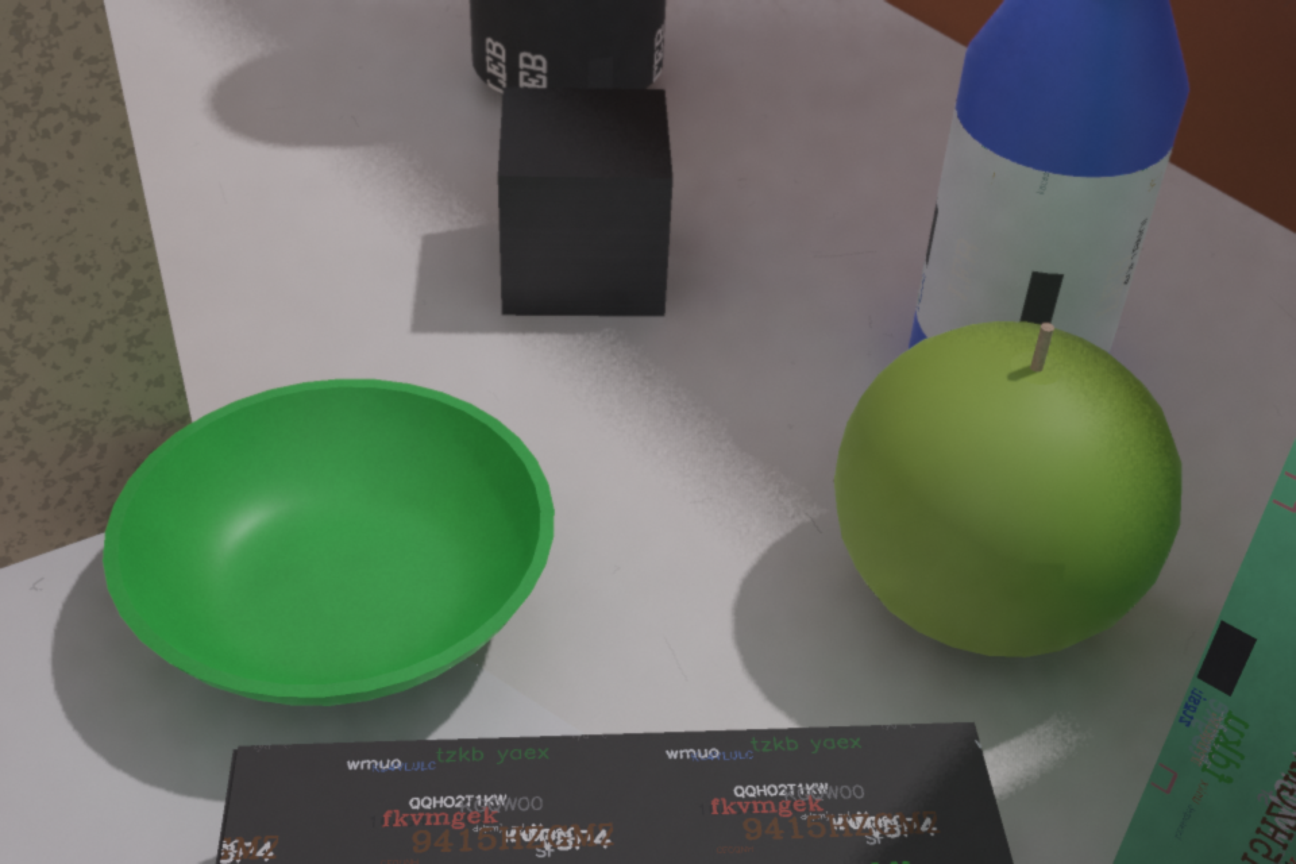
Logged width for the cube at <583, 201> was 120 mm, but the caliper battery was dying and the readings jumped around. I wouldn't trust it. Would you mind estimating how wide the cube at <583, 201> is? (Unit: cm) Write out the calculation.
Depth ≈ 39.4 cm
Endpoints: (498, 201), (671, 202)
Apparent span = √((671 - 498)² + (202 - 201)²) = 173 px
Focal length ≈ 1560 px
Actual span = depth · apparent span / focal length = 39.4 · 173 / 1560 = 4.4 cm
